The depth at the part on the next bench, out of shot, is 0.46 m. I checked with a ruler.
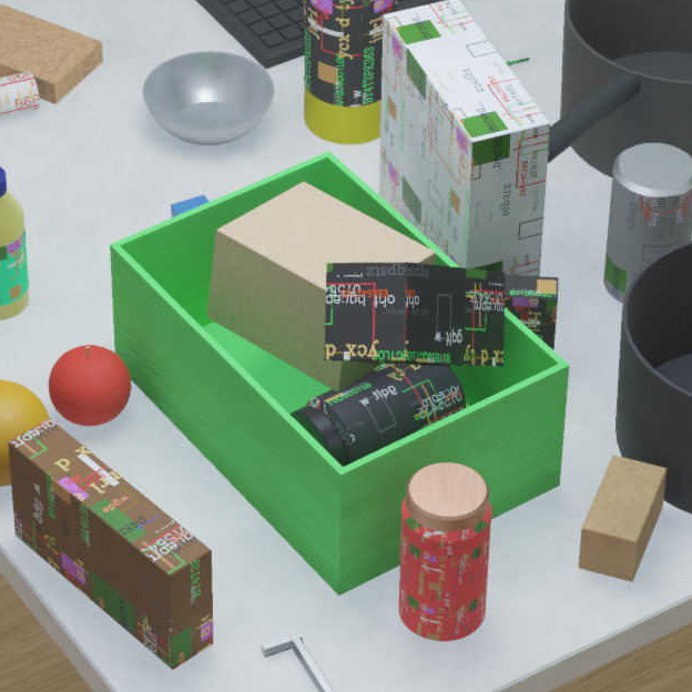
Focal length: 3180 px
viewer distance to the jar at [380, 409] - 2.32 m
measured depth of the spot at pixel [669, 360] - 2.46 m
